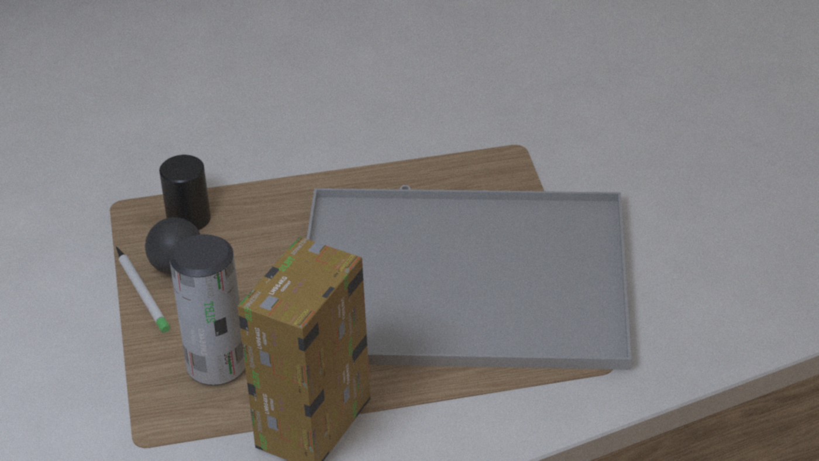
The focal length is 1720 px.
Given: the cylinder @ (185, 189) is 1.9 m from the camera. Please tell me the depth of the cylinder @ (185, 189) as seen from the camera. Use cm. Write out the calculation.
Distance = 190.0 cm (given)
Answer: 190.0 cm
